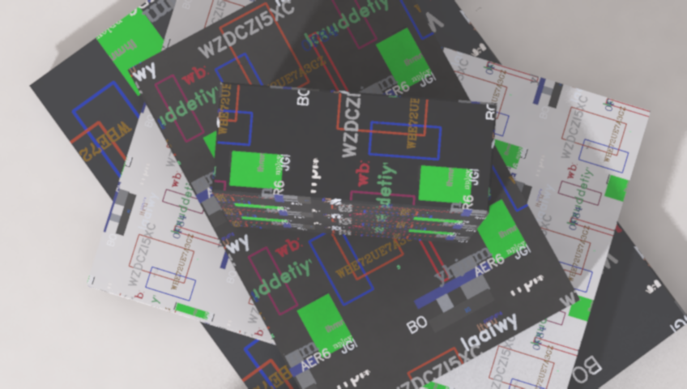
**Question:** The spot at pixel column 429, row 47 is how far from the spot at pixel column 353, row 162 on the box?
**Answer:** Approximately 18.3cm

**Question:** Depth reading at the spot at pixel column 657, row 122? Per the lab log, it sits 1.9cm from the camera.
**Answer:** I think there's been a mix-up: it looks like 110.7cm, not 1.9cm.

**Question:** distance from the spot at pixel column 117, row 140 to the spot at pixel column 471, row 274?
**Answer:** Approximately 16.8cm

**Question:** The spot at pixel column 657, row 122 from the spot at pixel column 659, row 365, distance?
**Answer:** Approximately 10.5cm

